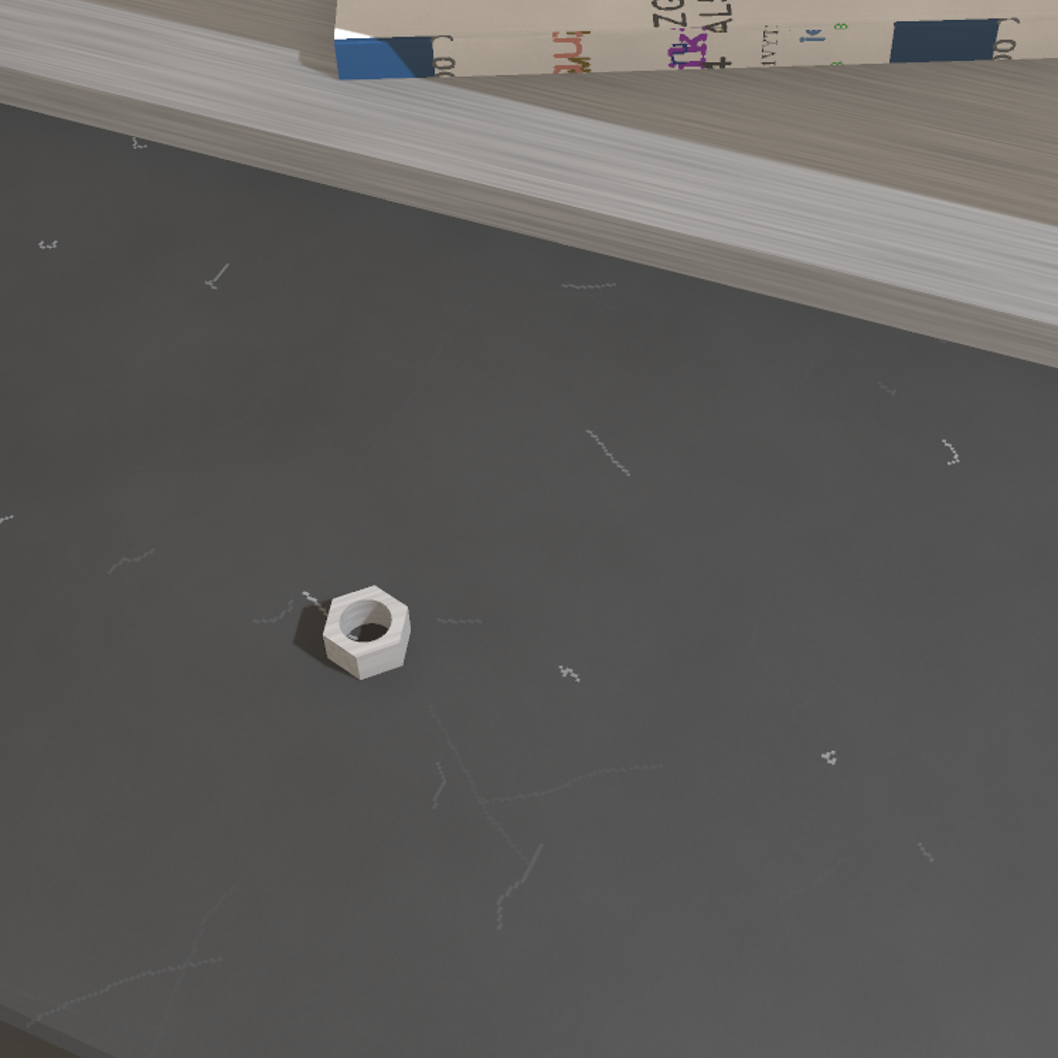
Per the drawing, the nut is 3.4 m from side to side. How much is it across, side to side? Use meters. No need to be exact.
About 0.02 m, going by the photo. Is 3.4 m a typo?

